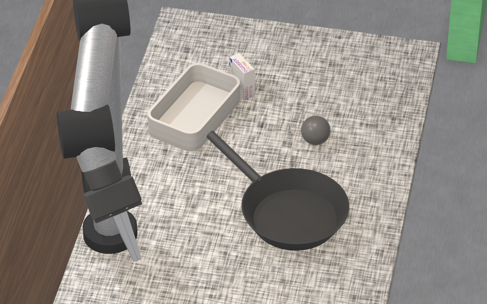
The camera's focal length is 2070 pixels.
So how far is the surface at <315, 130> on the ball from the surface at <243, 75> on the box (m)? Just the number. 0.24
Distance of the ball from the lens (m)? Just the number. 4.76
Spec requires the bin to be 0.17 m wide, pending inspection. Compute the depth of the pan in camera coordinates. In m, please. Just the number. 4.66
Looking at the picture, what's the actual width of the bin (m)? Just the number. 0.15
